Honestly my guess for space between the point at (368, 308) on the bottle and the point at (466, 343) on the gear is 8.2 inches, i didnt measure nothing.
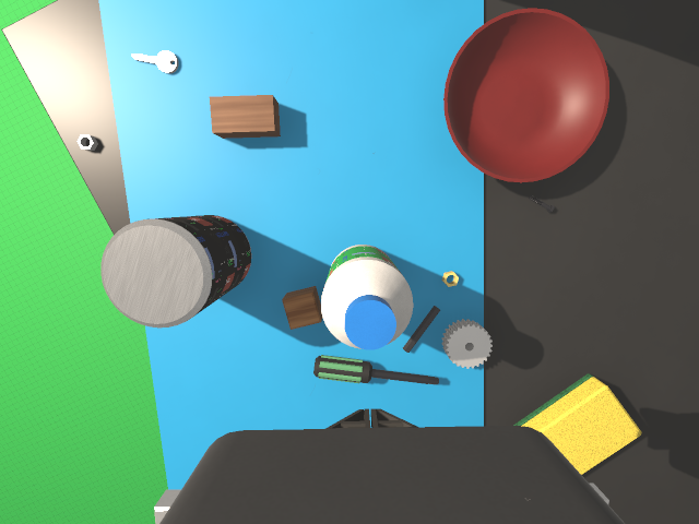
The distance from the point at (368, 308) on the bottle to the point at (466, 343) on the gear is 6.9 inches.
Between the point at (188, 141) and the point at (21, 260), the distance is 40.4 inches.
